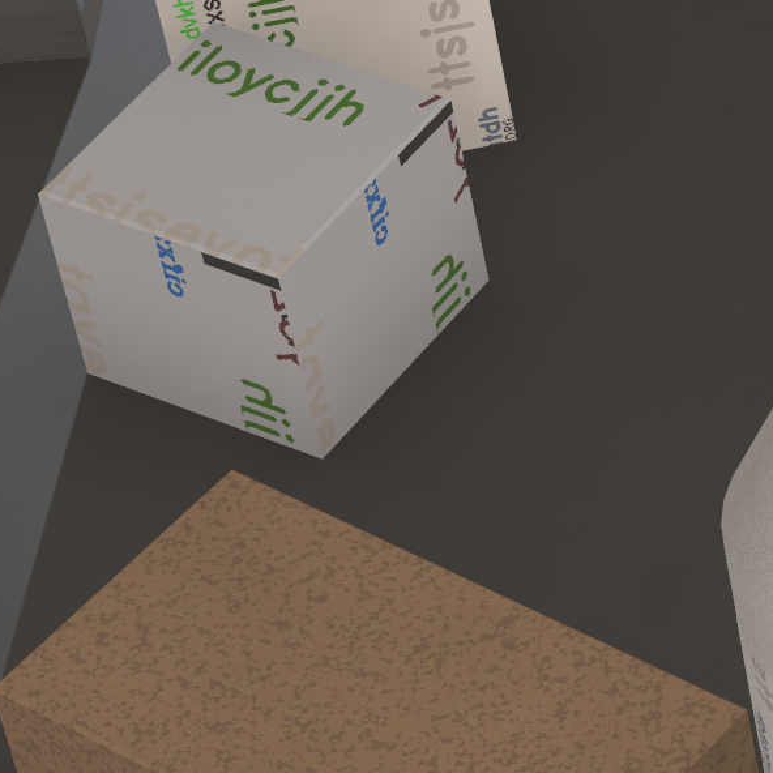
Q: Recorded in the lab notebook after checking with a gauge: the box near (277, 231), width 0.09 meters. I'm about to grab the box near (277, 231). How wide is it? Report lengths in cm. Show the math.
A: Physical size = 9.0 cm, as given
There's nothing to calculate: the width is 9.0 cm.
